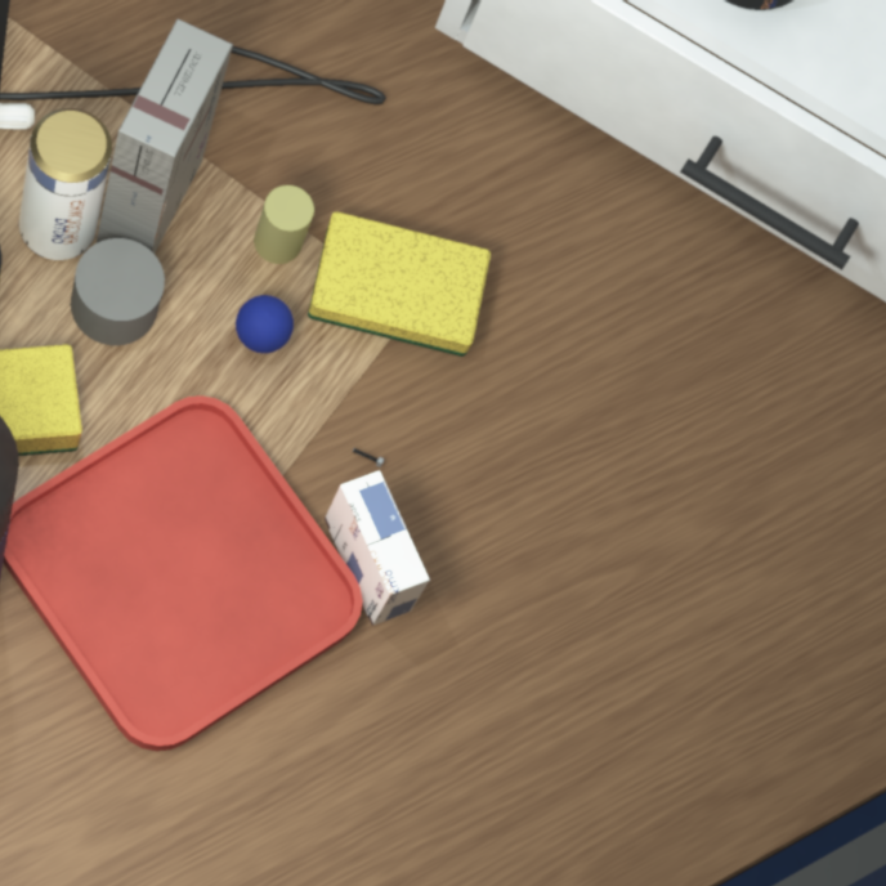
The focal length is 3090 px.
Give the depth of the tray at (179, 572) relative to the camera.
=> 2.04 meters
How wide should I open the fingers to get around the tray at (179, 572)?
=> 0.19 meters
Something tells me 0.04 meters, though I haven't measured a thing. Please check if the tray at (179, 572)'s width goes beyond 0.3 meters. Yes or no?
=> No
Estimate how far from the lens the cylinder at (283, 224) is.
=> 2.07 meters
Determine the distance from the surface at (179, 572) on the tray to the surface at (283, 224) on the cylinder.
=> 0.24 meters
